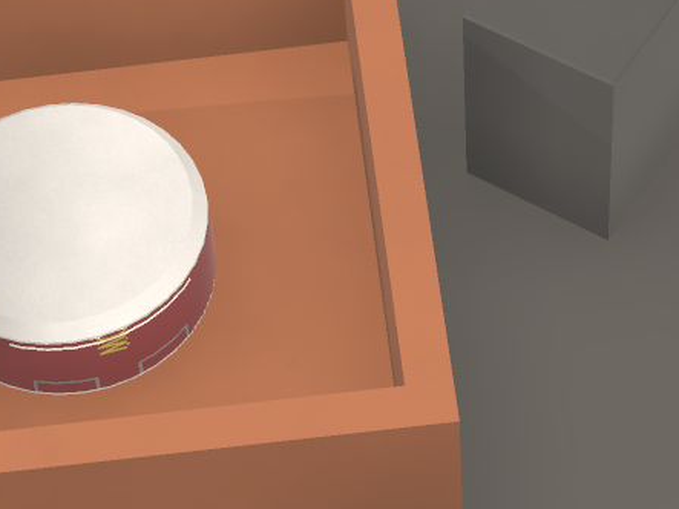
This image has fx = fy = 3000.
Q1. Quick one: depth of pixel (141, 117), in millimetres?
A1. 880 millimetres.

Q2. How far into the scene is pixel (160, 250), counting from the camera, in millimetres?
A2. 847 millimetres.

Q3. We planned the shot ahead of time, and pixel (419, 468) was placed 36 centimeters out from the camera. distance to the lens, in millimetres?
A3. 360 millimetres.

